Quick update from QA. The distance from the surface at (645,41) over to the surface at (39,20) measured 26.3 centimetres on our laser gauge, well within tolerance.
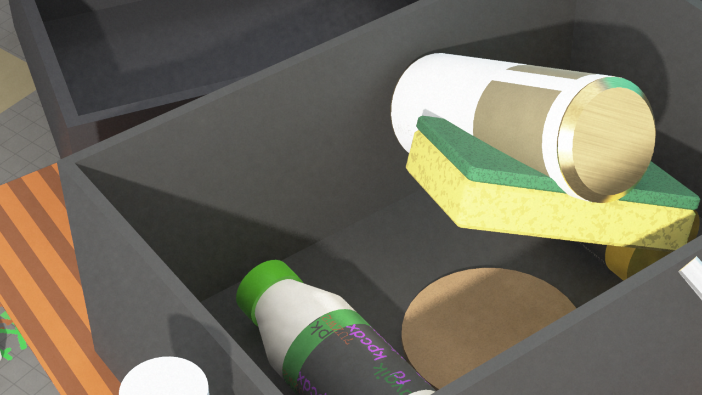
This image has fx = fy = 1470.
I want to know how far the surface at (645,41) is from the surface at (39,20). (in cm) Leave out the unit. 26.3
